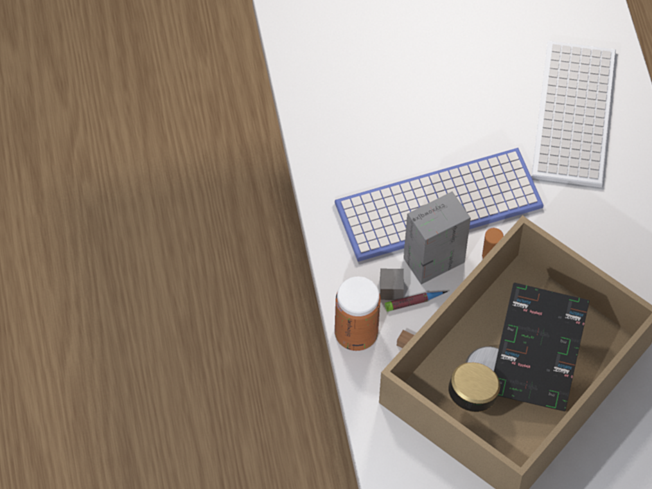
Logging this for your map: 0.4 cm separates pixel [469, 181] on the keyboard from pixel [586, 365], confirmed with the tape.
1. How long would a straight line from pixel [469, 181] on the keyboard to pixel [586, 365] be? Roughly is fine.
Roughly 0.4 m. The 0.4 cm figure must have the wrong number or unit.
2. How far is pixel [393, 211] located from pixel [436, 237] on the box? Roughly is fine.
0.2 m
